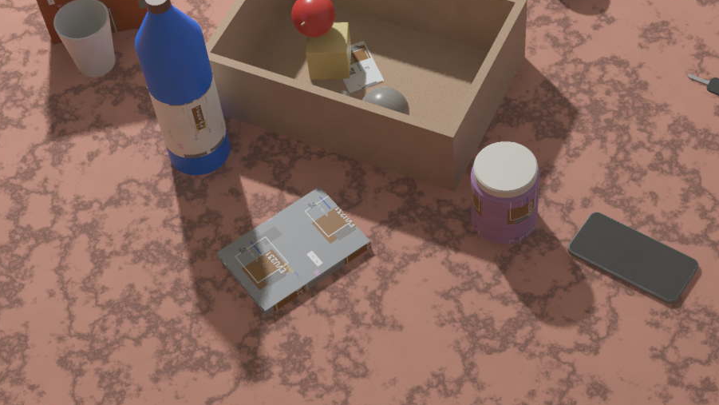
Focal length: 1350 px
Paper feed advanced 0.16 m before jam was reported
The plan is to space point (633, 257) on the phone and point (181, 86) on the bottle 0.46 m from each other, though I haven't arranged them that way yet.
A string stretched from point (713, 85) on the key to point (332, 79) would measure 0.54 m.
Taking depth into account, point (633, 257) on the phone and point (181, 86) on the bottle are 0.62 m apart.
